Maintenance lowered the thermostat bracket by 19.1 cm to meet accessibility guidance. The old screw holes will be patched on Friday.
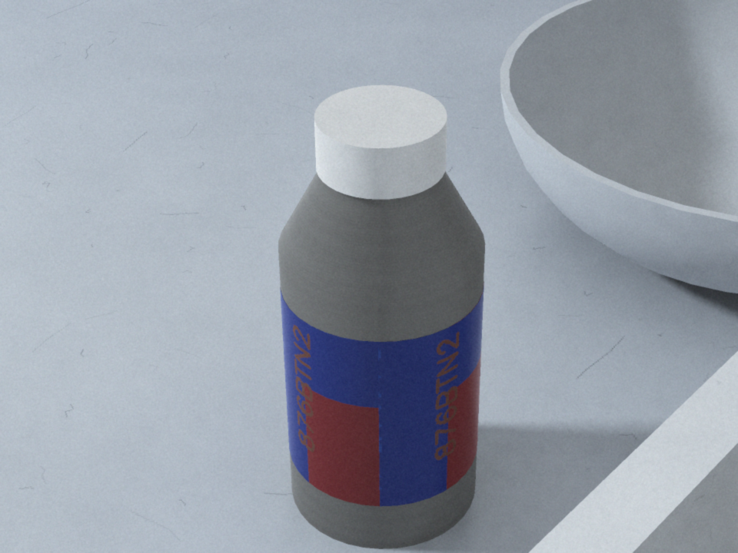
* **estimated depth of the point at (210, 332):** 44.6 cm
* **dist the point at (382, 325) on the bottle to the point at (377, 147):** 4.2 cm
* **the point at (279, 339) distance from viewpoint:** 44.2 cm
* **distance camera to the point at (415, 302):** 32.6 cm
